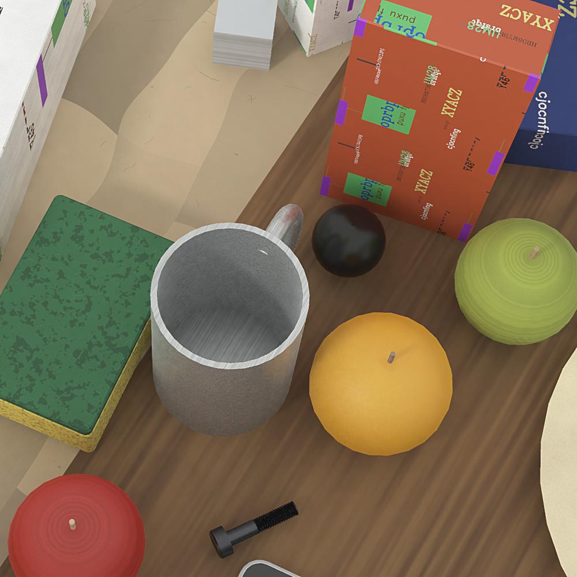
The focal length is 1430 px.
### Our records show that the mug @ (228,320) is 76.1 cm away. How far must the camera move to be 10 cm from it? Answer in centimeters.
66.1 cm

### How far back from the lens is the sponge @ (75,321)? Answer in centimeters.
about 72 cm

